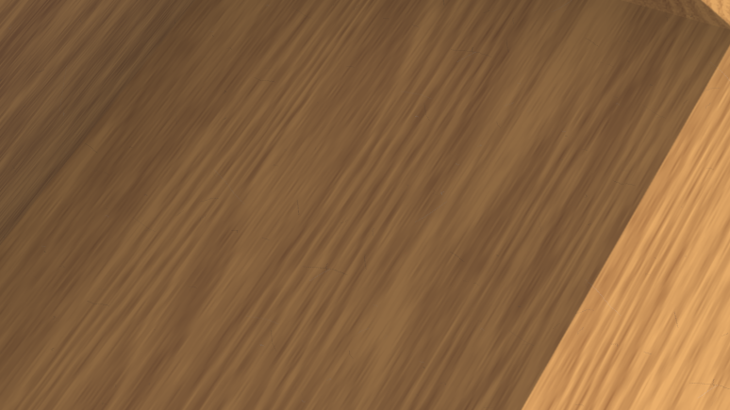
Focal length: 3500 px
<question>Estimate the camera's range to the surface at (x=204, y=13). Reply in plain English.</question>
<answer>Along the camera's viewing axis, the surface at (x=204, y=13) is 64.2 cm out.</answer>
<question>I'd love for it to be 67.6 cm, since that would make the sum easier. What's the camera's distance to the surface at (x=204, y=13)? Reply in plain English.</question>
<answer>The distance between the lens and the surface at (x=204, y=13) is 64.2 cm.</answer>
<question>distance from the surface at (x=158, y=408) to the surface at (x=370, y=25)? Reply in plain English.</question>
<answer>The surface at (x=158, y=408) and the surface at (x=370, y=25) are 11.1 cm apart.</answer>
